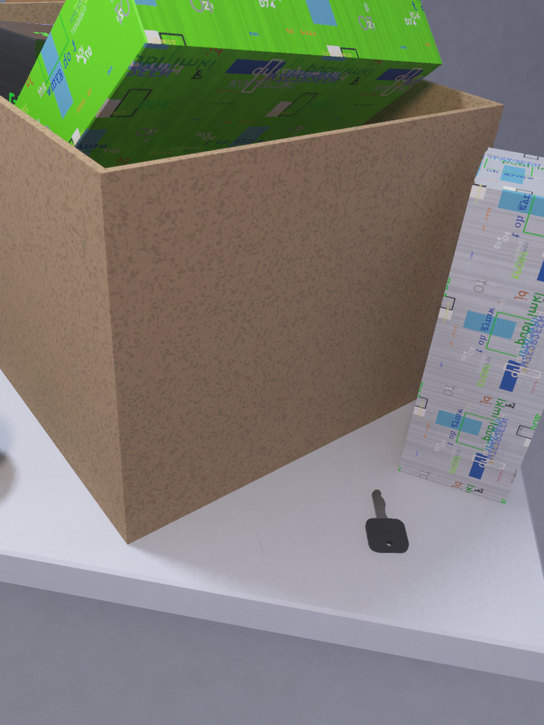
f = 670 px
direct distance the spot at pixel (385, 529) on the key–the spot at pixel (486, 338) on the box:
13 centimetres
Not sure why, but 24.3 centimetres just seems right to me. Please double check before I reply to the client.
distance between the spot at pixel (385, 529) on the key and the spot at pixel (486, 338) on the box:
13 centimetres
